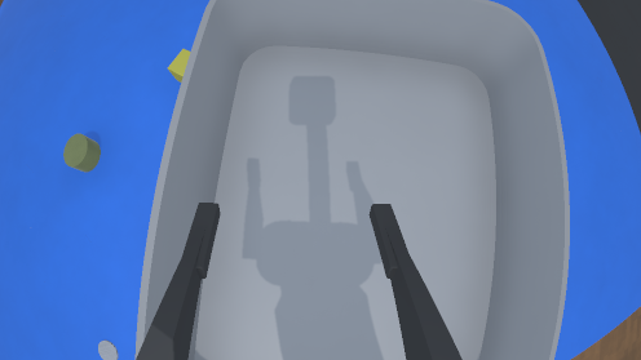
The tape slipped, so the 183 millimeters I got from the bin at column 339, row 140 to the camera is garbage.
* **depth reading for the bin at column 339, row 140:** 235 millimeters
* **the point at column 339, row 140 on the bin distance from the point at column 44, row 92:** 344 millimeters
